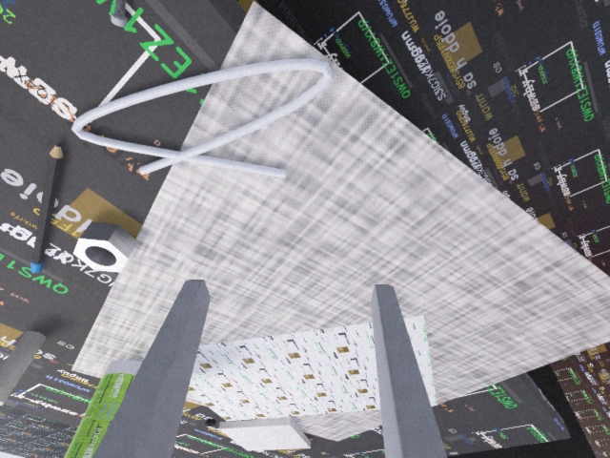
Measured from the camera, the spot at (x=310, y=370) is 380 millimeters away.
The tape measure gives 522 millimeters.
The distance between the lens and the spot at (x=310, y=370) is 522 millimeters.
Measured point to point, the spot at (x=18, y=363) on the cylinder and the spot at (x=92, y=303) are 138 millimeters apart.
